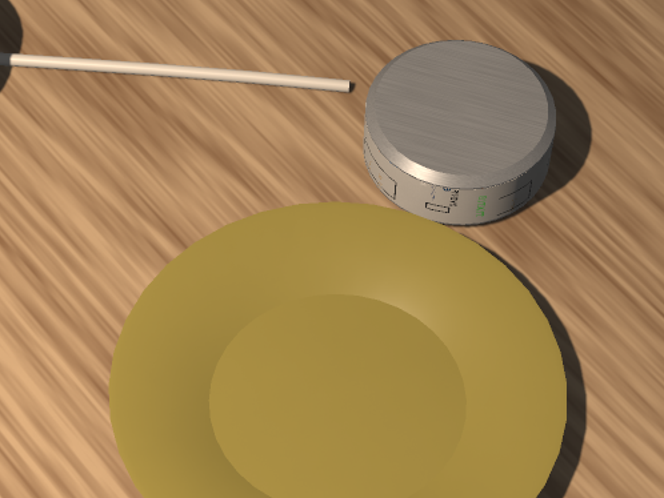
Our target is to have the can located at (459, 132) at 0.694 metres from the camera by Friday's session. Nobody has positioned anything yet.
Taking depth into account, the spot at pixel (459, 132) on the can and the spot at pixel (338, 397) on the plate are 0.133 metres apart.
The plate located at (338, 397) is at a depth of 0.878 metres.
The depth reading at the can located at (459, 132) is 0.922 metres.
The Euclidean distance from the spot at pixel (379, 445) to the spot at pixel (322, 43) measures 0.223 metres.
